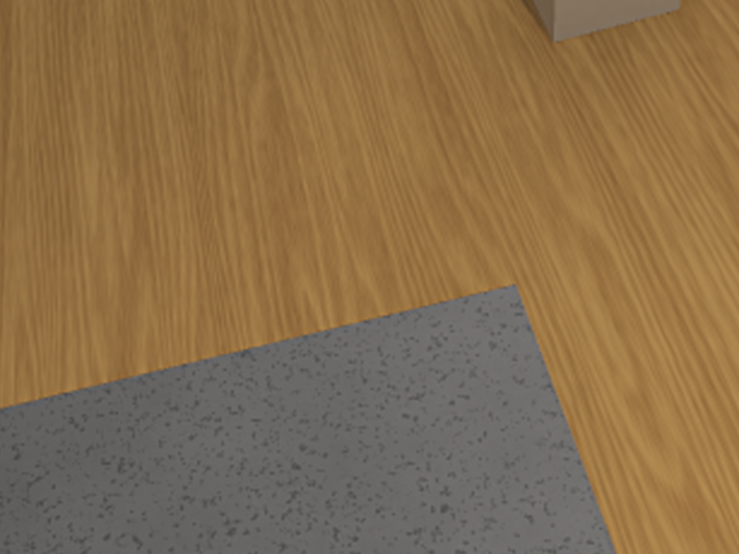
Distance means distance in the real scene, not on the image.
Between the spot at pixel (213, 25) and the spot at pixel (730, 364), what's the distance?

94.9 cm

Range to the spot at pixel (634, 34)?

144.8 cm

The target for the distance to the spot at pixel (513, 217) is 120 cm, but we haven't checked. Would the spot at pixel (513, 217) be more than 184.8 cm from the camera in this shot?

no

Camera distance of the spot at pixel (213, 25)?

159.8 cm

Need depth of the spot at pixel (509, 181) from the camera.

131.1 cm

